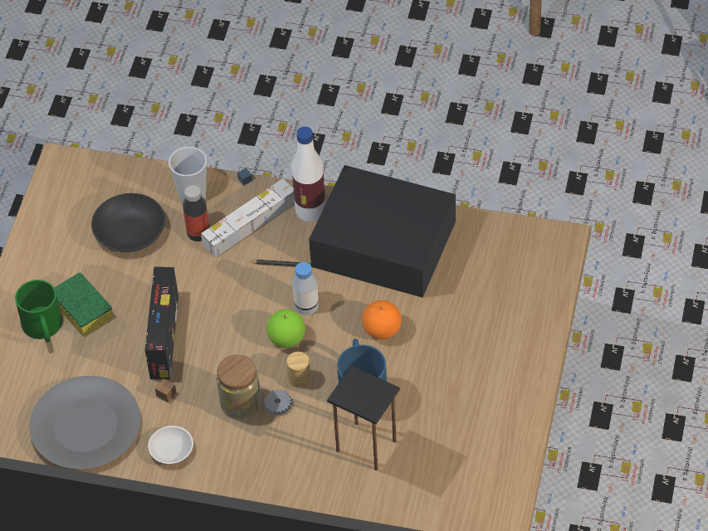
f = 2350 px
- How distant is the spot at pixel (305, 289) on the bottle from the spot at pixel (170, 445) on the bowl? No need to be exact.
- ~0.4 m
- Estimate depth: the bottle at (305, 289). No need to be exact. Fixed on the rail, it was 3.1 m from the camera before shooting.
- 3.1 m
